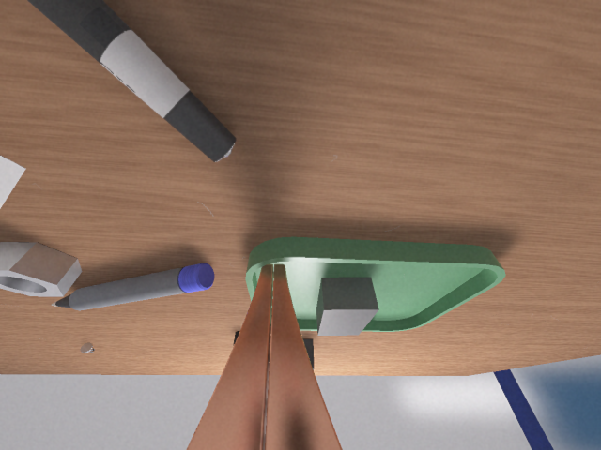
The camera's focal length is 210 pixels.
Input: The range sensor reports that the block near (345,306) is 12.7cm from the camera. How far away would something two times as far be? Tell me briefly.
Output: That comes to 25.4cm.
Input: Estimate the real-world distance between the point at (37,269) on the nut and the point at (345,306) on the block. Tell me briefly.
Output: It comes to 16.7cm.
